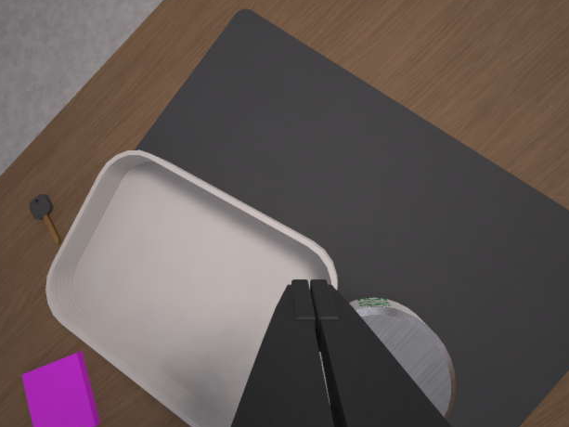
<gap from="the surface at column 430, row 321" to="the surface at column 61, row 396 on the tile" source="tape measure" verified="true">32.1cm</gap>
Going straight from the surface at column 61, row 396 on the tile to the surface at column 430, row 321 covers 32.1cm.
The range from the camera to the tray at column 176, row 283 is 23.9cm.
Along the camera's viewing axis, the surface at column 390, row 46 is 22.4cm out.
